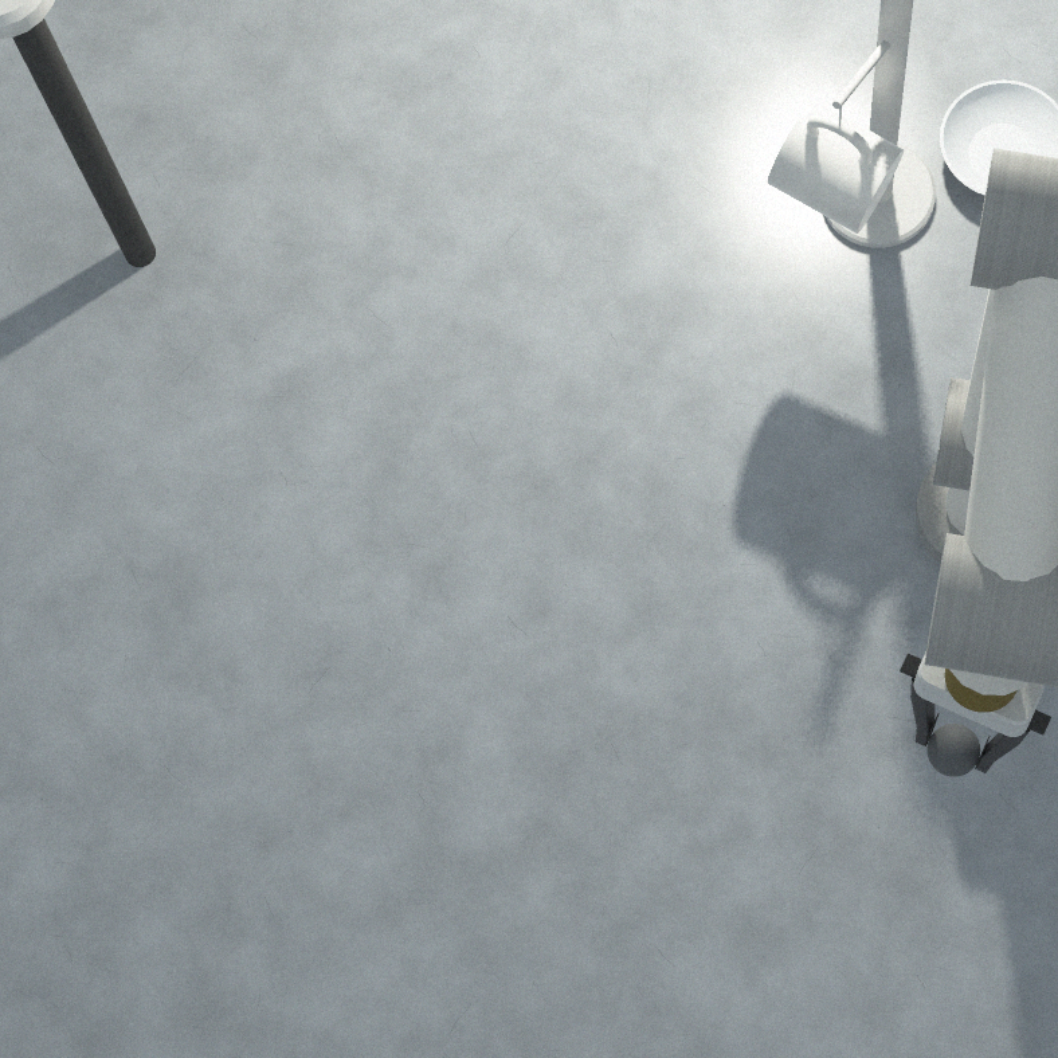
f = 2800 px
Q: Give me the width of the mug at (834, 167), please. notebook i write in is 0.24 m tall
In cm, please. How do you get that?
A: Depth ≈ 225.5 cm
Endpoints: (785, 139), (883, 193)
Span in the image = sqrt((883 - 785)^2 + (193 - 139)^2) = 112 px
Physical span = depth * span in the image / focal length = 225.5 * 112 / 2800 = 9.0 cm
